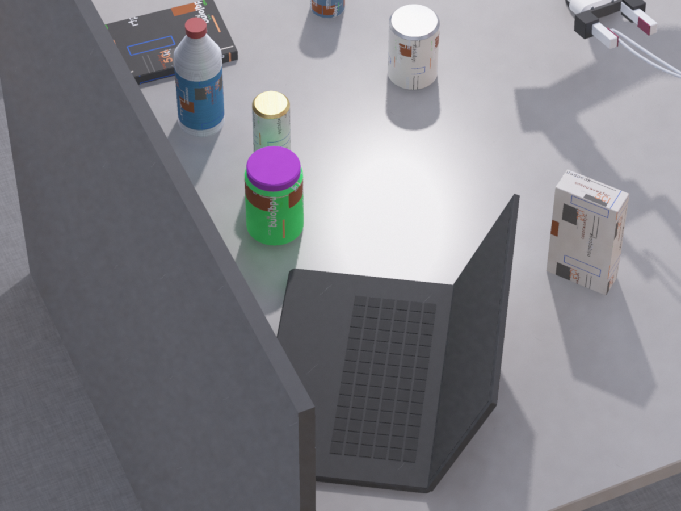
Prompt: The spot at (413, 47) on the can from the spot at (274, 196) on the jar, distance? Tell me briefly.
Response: Straight line: 0.36m.

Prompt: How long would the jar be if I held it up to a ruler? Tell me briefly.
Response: Maybe 0.14m.

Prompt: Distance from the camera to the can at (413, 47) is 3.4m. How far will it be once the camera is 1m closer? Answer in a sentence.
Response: Going by the figure you gave, it's 2.4m.

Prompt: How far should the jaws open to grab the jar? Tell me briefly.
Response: 0.08m

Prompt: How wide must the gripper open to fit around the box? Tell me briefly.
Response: 0.1m

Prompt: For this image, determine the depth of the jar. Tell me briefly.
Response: 3.19m.

